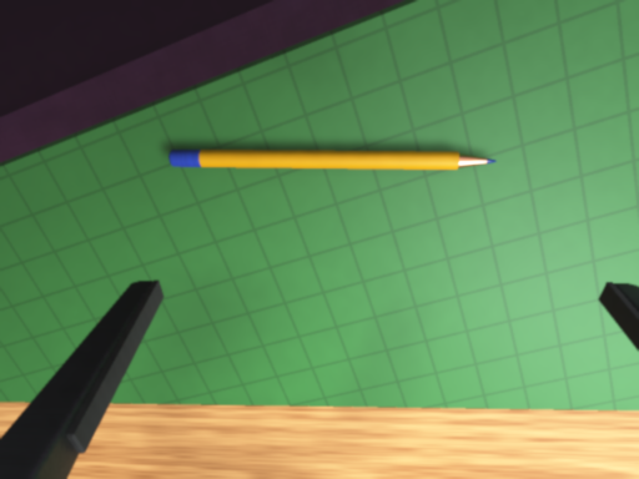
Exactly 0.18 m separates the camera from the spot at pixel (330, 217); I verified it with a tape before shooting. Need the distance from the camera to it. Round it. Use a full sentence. The spot at pixel (330, 217) has a depth from the camera of 0.18 m.
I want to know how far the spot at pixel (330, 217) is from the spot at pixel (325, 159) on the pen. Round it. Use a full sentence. The straight-line distance between the spot at pixel (325, 159) on the pen and the spot at pixel (330, 217) is 0.03 m.
